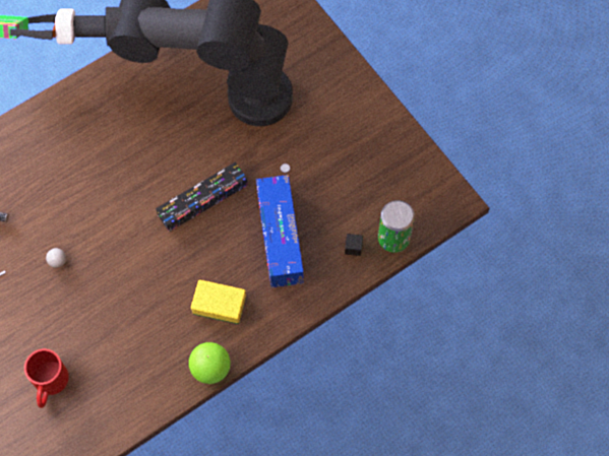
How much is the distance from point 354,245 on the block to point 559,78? The segment joining point 354,245 on the block and point 559,78 has a length of 4.2 feet.
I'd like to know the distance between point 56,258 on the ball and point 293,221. Straight-line distance, point 56,258 on the ball to point 293,221: 1.6 feet.
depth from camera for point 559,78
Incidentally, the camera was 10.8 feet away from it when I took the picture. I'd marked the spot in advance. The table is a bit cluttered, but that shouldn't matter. The camera is separated from point 559,78 by 10.8 feet.
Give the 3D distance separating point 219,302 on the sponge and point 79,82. Going straight from point 219,302 on the sponge to point 79,82 covers 1.9 feet.
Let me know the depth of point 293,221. Seen from the camera, point 293,221 lies at a depth of 7.5 feet.
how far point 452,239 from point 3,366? The Euclidean distance from point 452,239 to point 3,366 measures 4.3 feet.
